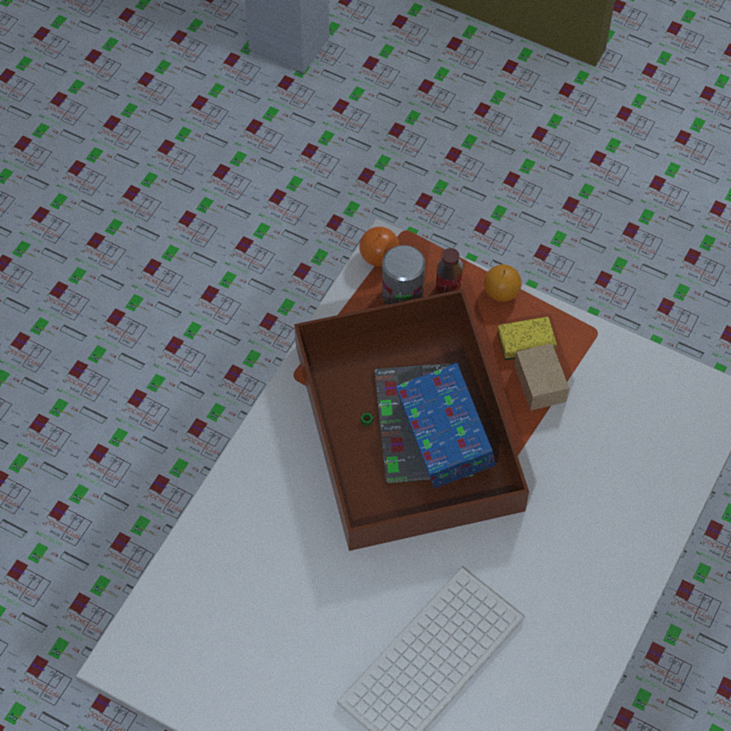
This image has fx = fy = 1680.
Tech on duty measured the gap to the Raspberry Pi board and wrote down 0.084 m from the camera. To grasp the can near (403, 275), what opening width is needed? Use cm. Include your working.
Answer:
Distance ≈ 287.8 cm
Opposite edges: (382, 274), (423, 275)
Apparent span = √((423 − 382)² + (275 − 274)²) = 41 px
Real span = distance × apparent span ÷ focal length = 287.8 × 41 ÷ 1680 = 7.0 cm
